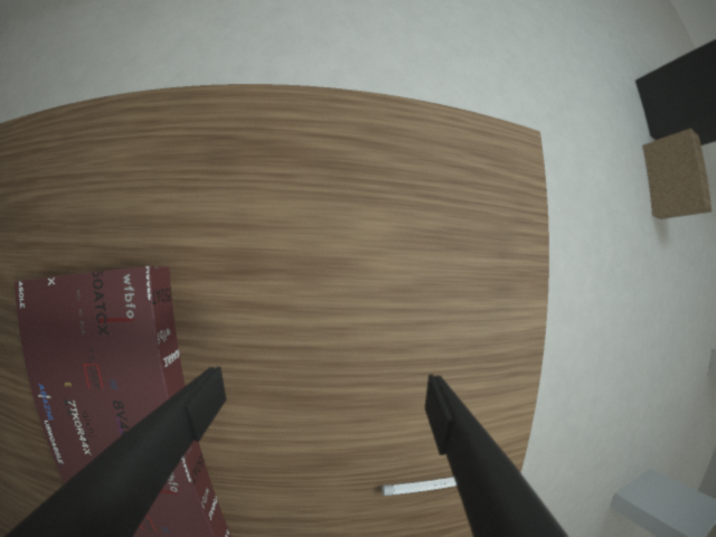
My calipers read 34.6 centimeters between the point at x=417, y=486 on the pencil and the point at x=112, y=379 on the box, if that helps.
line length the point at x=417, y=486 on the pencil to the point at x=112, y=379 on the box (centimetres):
34.6
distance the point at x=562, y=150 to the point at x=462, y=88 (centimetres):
64.2
